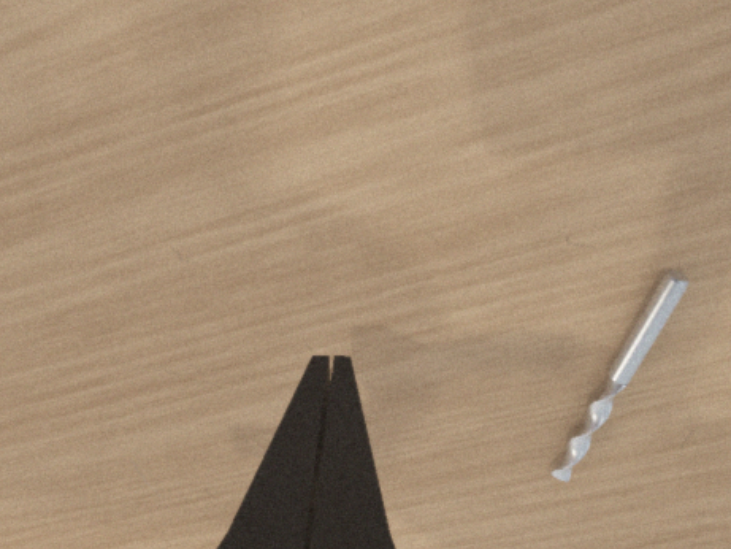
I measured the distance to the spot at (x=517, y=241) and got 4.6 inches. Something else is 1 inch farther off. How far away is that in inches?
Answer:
5.6 inches
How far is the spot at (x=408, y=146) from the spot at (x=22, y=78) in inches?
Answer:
2.4 inches
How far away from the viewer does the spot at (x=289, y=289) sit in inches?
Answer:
4.9 inches
